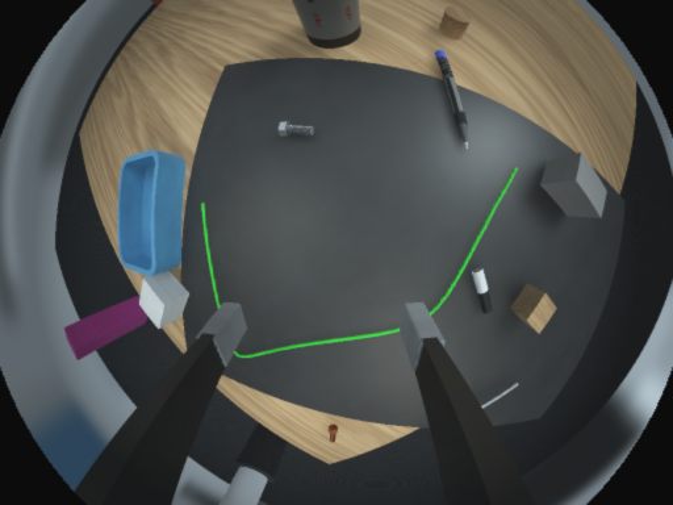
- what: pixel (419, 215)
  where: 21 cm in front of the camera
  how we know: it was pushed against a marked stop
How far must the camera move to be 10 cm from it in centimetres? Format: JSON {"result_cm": 11}
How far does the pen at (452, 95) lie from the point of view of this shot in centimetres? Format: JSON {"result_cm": 17.1}
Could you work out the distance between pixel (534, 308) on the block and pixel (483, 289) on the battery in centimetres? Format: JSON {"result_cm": 7.2}
